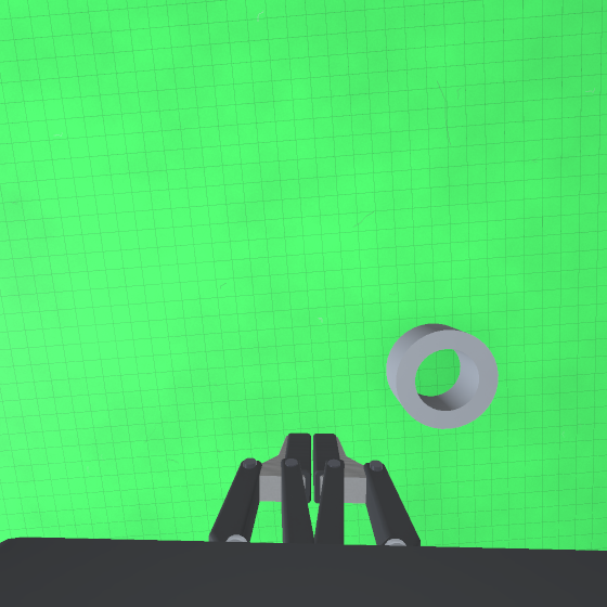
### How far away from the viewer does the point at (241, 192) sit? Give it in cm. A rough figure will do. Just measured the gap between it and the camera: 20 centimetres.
20 centimetres

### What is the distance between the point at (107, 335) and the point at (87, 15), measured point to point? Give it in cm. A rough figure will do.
19 centimetres

